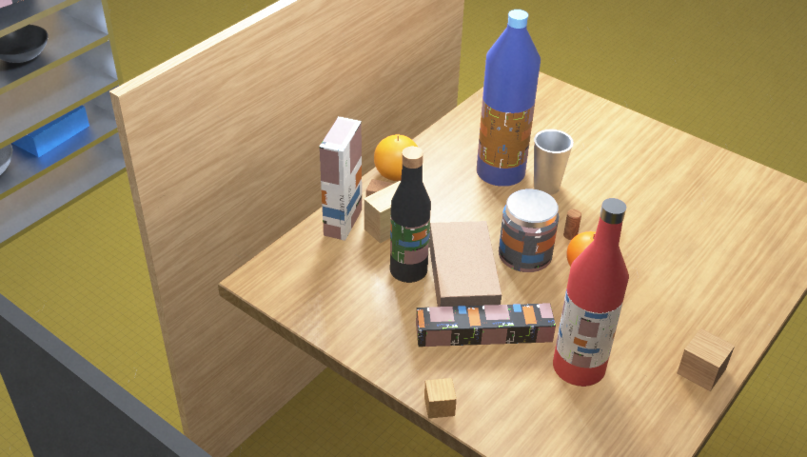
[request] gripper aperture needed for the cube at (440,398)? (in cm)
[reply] 4
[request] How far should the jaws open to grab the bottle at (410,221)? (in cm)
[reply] 6
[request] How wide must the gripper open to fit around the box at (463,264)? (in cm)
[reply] 10
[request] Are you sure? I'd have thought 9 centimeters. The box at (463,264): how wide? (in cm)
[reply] 10
